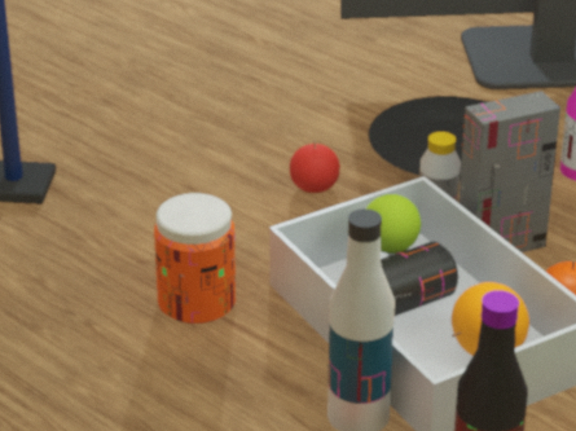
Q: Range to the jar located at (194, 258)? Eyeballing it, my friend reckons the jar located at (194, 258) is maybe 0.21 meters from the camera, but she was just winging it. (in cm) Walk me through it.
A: Actual size ≈ 13.4 cm
Endpoints: (194, 194), (194, 322)
Size in the image = 322 - 194 = 128 px
Focal length ≈ 1570 px
Distance = focal length * actual size / size in the image = 1570 * 13.4 / 128 = 164.4 cm
